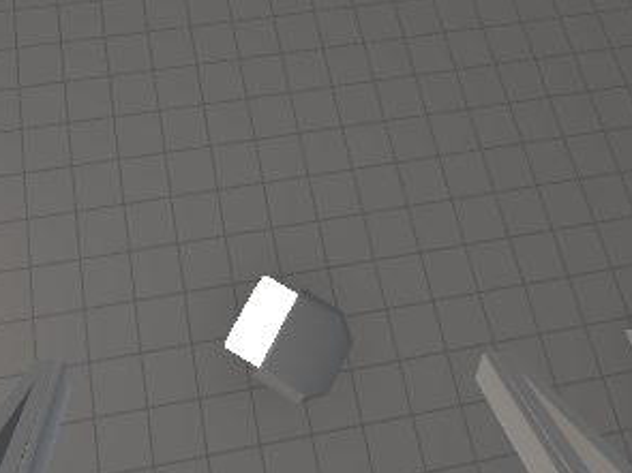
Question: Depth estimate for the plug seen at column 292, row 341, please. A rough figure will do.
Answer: 14 cm

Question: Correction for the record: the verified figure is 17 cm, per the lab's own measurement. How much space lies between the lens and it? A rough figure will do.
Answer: 17 cm

